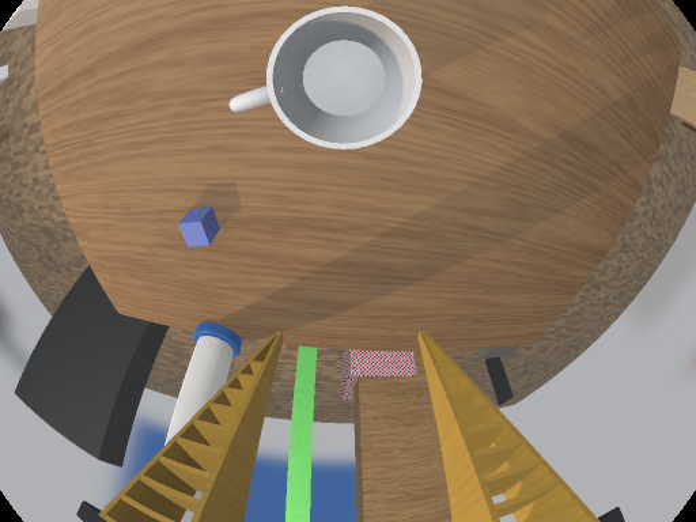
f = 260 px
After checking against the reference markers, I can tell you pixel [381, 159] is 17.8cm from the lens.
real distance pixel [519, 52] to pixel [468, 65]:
4.8cm.
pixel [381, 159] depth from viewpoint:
17.8cm.
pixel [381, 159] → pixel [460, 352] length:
205.8cm.
